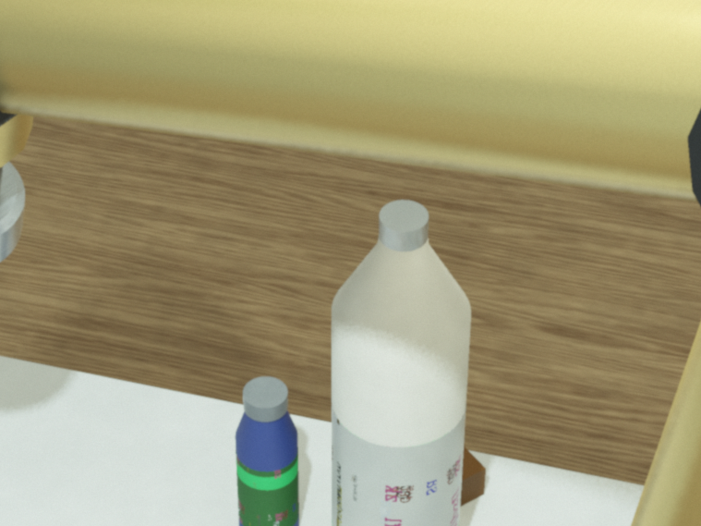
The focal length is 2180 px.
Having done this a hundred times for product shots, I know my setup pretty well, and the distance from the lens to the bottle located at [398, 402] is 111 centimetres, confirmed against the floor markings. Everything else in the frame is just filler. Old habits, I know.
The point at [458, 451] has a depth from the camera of 116.3 centimetres.
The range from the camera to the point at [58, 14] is 85.3 centimetres.
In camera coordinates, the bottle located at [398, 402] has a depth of 111 centimetres.
